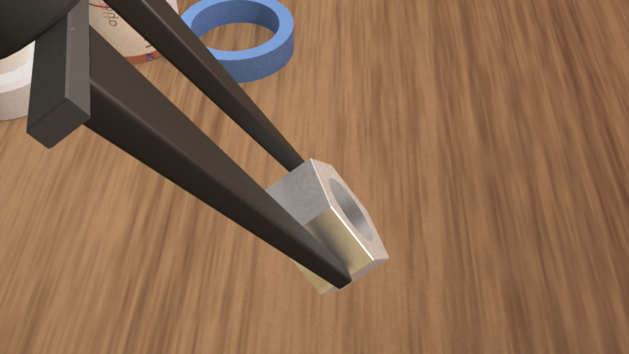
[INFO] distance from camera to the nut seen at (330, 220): 228 millimetres.
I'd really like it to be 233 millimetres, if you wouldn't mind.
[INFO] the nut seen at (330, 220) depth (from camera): 228 millimetres.
